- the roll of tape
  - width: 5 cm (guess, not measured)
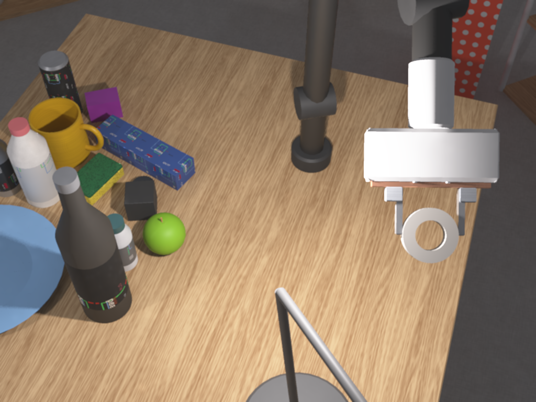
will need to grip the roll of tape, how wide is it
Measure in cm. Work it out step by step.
Depth ≈ 75.7 cm
Edges: (402, 231), (458, 239)
Apparent span = √((458 − 402)² + (239 − 231)²) = 57 px
Focal length ≈ 720 px
Real span = depth × apparent span ÷ focal length = 75.7 × 57 ÷ 720 = 6.0 cm
